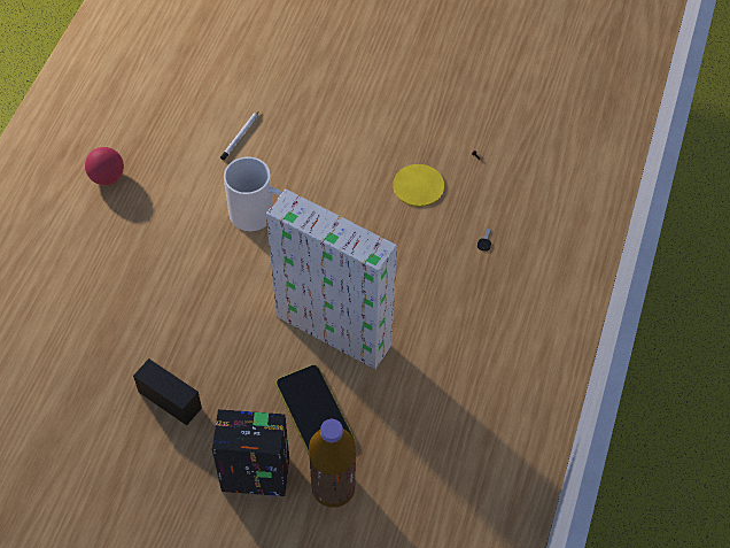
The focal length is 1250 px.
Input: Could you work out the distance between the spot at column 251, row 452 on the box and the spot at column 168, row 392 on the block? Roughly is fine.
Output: Approximately 22 centimetres.
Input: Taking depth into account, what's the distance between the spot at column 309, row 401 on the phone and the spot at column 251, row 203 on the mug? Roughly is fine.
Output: That's roughly 35 centimetres.
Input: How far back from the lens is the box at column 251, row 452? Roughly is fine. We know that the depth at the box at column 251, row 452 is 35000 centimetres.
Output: I think there's been a mix-up: it looks like 175 centimetres, not 35000 centimetres.
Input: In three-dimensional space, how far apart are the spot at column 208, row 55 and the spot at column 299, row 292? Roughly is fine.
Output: Roughly 64 centimetres.
